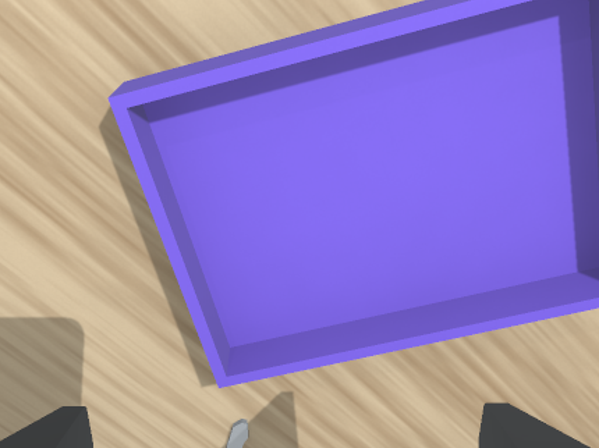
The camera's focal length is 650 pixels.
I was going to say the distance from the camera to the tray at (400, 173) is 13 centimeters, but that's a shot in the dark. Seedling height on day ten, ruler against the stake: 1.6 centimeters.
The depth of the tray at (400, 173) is 20 centimeters.
